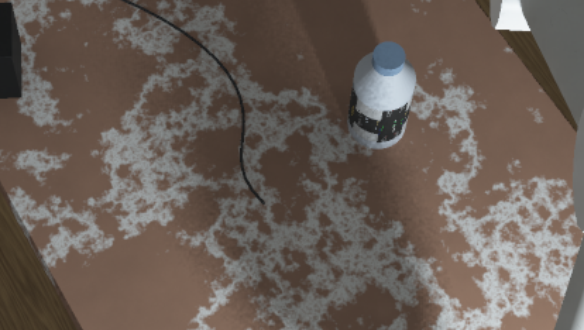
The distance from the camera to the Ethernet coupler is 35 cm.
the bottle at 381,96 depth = 143.5 cm.
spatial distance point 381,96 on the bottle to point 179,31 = 25.4 cm.
